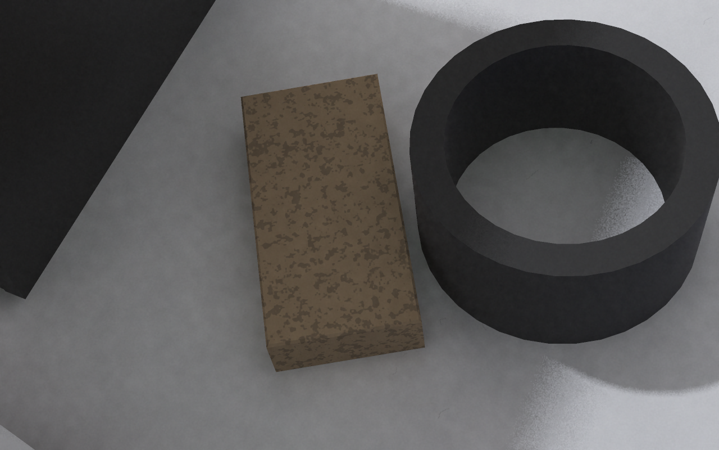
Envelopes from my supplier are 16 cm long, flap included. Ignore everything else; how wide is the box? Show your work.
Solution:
Depth ~ 40.4 cm
Endpoints: (255, 234), (401, 210)
Span in the image = sqrt((401 - 255)**2 + (234 - 210)**2) = 148 px
Focal length ~ 1190 px
True span = depth * span in the image / focal length = 40.4 * 148 / 1190 = 5.0 cm
